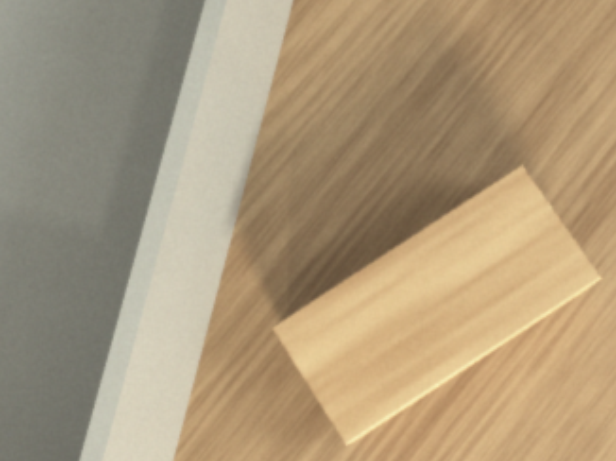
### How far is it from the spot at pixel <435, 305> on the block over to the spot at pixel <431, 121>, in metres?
The distance is about 0.06 m.

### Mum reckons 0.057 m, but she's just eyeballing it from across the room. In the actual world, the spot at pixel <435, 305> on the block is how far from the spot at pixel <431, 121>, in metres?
About 0.06 m, straight-line.

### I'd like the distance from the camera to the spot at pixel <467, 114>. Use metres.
Roughly 0.247 m.

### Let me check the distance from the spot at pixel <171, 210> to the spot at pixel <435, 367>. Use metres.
I get 0.072 m.

